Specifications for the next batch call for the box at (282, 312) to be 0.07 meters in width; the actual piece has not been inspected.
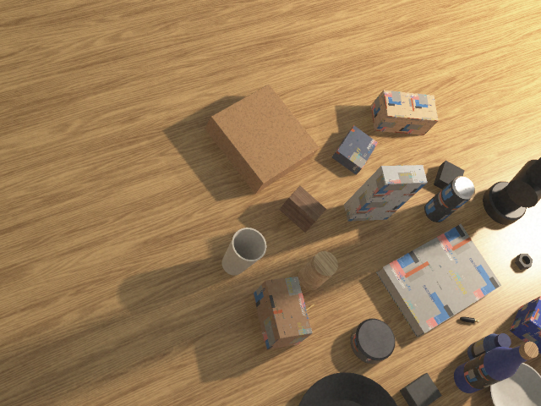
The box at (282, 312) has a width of 0.1 meters.
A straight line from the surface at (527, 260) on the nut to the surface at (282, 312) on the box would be 0.64 meters long.
